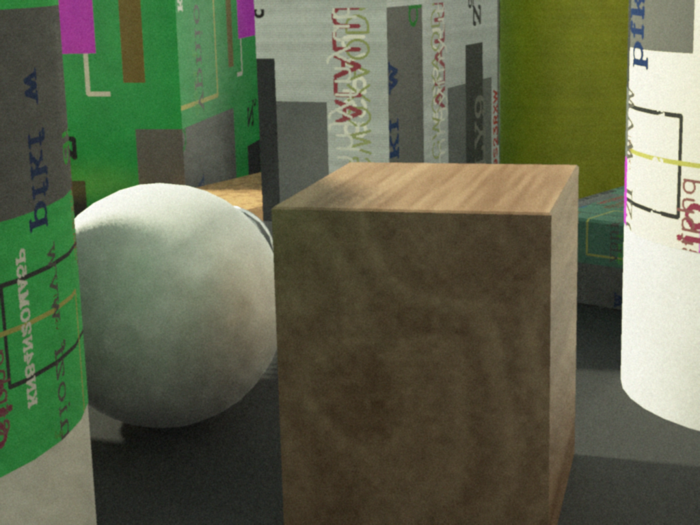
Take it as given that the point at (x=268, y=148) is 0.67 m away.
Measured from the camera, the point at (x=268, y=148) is 0.67 m away.
